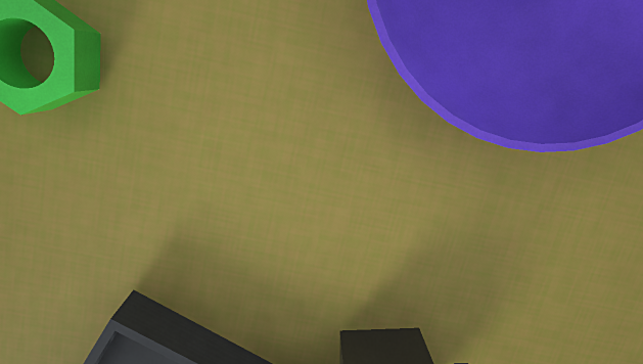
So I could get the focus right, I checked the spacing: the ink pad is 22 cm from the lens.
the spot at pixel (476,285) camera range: 20.9 cm.
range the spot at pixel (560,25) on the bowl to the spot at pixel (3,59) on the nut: 22 cm.
